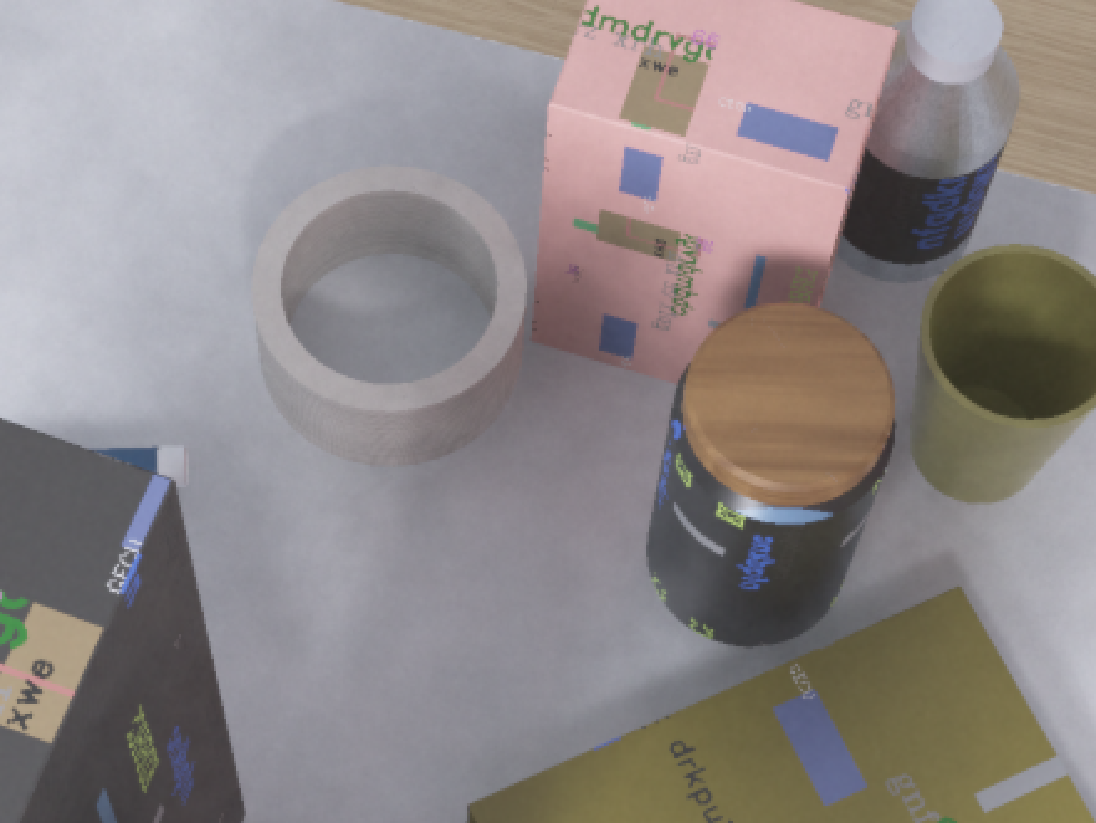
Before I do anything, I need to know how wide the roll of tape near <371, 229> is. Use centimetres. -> 9.3 cm.
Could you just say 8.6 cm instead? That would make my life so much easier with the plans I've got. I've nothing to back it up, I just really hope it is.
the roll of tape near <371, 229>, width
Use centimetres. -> 9.3 cm.
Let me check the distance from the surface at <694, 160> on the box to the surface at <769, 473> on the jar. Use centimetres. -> 10.1 cm.
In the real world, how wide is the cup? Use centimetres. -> 6.5 cm.
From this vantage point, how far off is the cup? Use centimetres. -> 99.8 cm.
